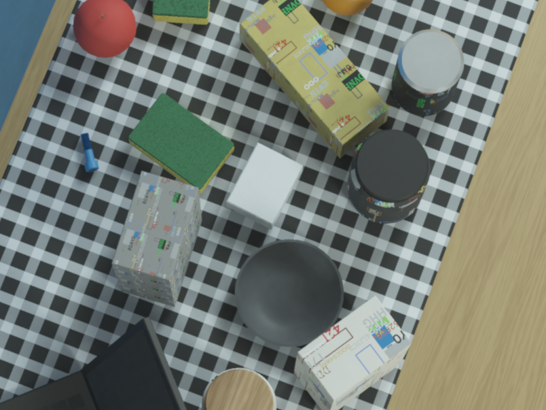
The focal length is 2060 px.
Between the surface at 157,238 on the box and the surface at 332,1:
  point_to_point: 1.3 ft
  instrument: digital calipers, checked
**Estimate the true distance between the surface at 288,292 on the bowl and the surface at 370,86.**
~0.9 ft

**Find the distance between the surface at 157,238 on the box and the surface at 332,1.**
1.3 ft

